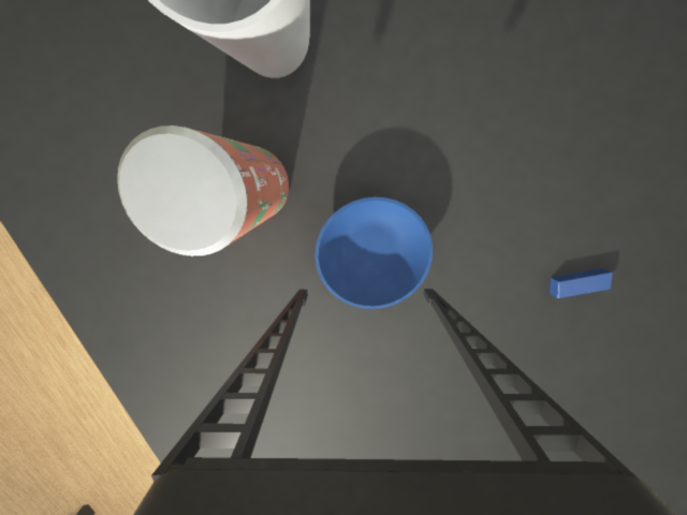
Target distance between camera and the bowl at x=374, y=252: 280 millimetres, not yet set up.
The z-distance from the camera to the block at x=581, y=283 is 270 millimetres.
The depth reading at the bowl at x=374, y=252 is 266 millimetres.
